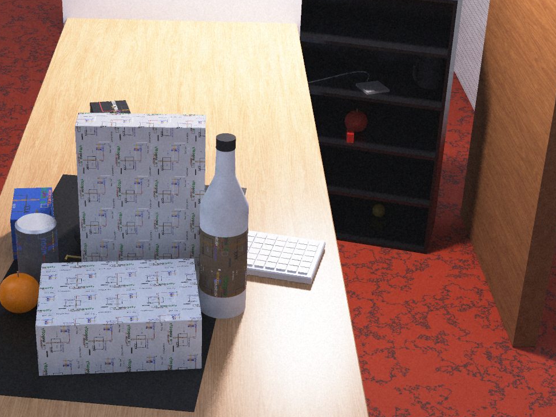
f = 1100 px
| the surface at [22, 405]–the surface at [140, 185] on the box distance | 0.39 m |
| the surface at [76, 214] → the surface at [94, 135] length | 0.4 m |
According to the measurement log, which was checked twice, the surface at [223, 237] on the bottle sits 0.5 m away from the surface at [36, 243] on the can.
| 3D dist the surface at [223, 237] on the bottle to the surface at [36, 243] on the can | 0.5 m |
